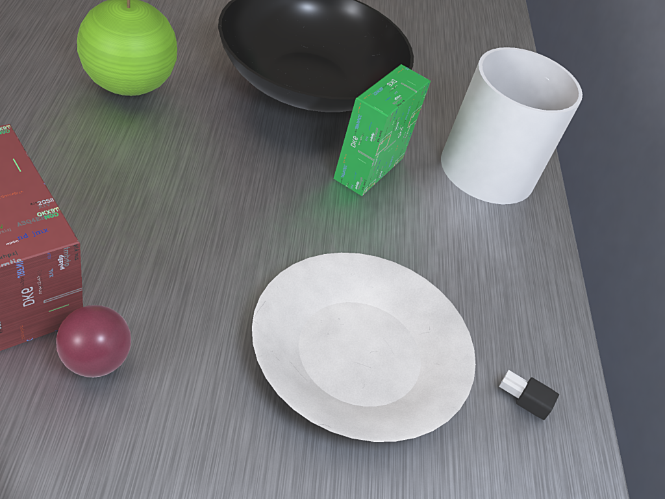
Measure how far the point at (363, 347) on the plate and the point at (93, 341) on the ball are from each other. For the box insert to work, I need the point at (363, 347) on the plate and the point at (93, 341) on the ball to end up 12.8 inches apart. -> 7 inches
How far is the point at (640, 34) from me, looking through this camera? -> 46.1 inches
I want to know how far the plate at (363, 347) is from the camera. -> 20.3 inches
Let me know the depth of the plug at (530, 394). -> 19.9 inches
